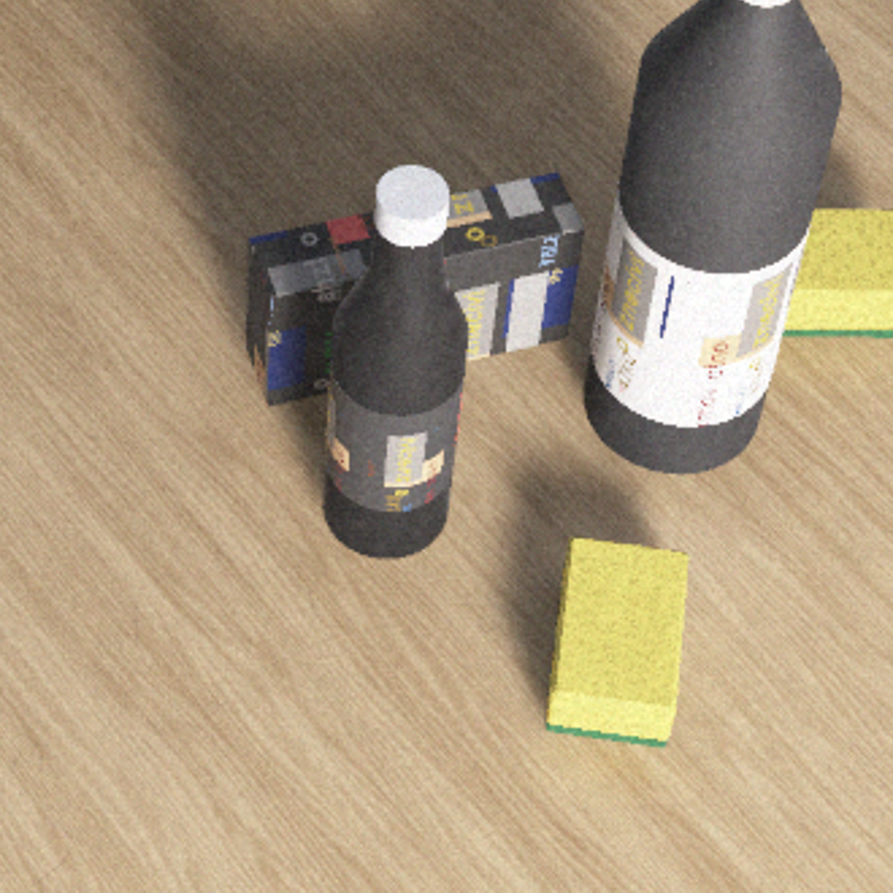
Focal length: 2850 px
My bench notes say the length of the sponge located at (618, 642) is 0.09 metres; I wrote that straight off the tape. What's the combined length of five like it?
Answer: 0.45 metres.
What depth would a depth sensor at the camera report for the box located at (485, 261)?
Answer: 1.34 metres.
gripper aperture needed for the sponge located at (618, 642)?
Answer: 0.06 metres.
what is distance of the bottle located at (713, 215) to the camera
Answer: 1.22 metres.
